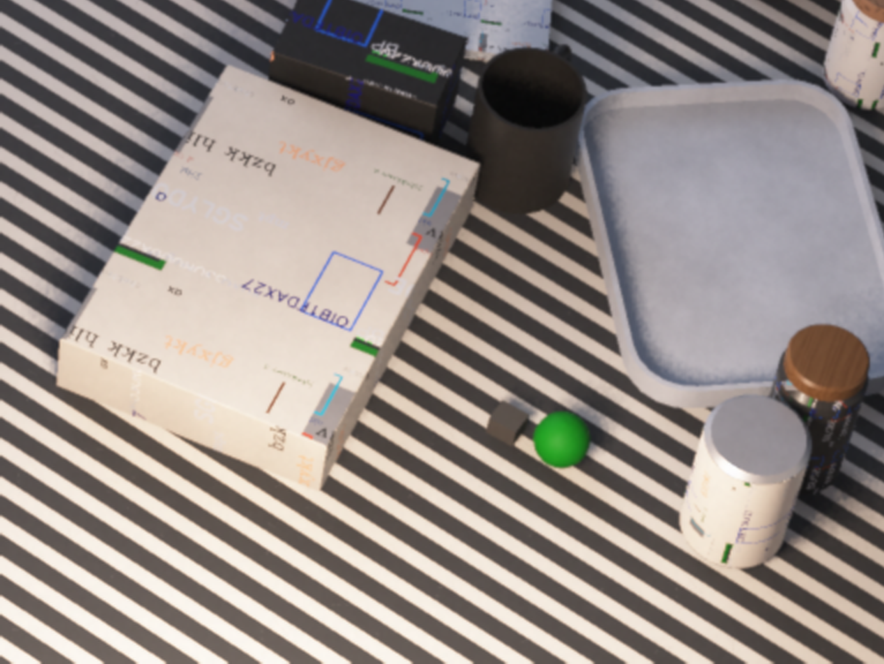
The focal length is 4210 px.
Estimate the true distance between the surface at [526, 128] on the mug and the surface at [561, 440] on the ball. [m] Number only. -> 0.24
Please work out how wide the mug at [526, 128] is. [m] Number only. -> 0.08
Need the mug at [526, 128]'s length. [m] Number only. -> 0.12
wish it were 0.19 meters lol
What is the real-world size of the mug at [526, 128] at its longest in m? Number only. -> 0.12
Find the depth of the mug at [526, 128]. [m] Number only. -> 3
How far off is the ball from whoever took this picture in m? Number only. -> 2.91
